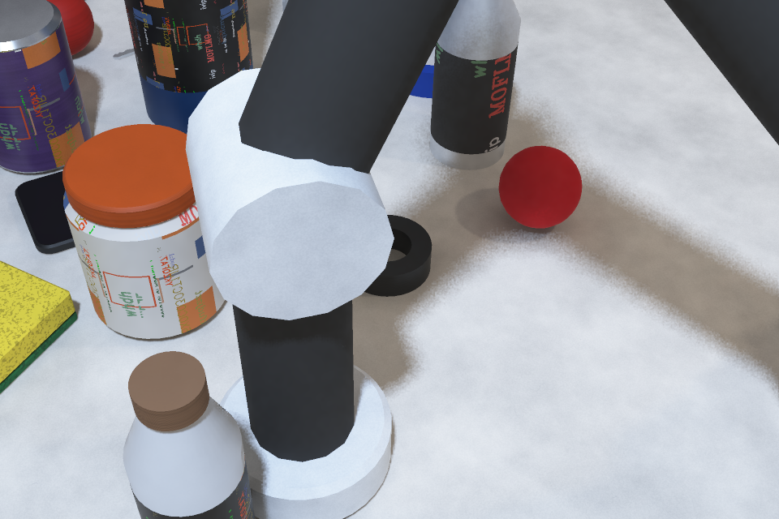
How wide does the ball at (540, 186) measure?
around 54 millimeters

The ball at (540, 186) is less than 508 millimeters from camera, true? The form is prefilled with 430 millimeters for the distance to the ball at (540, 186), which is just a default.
no

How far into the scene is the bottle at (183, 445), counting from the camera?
around 372 millimeters

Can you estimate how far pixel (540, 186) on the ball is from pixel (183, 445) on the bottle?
around 326 millimeters

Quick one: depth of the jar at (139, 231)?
around 512 millimeters

